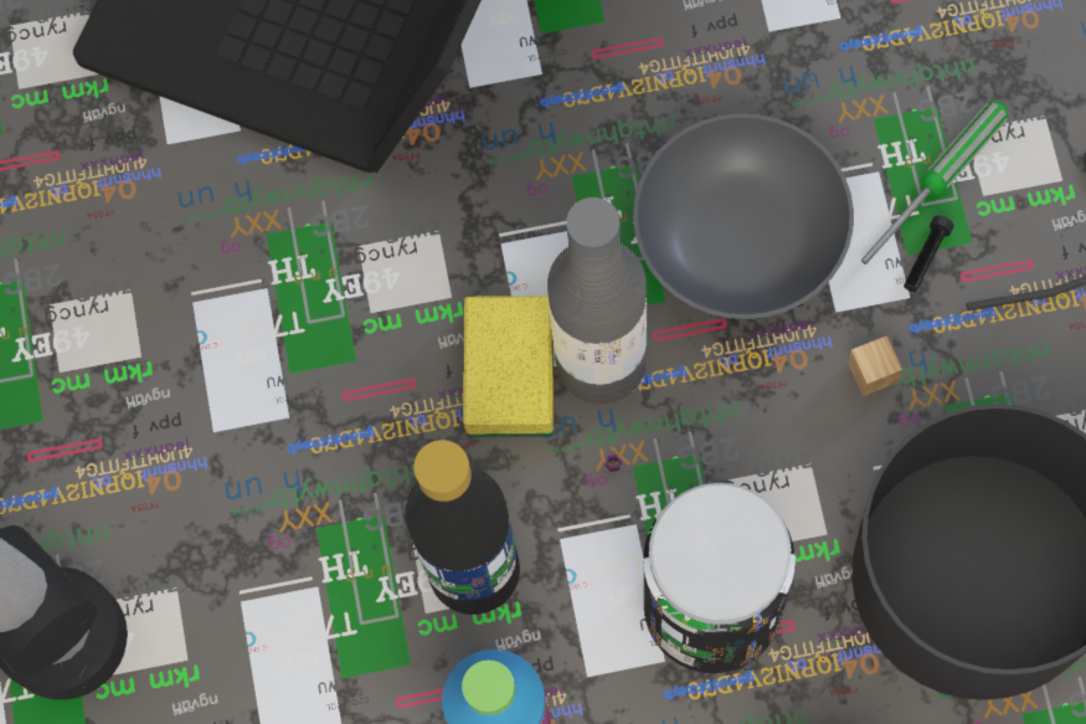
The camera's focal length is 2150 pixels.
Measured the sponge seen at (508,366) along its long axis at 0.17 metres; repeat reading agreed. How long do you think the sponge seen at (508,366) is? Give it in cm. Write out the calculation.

Physical size = 17.0 cm (as stated)
Answer: 17.0 cm
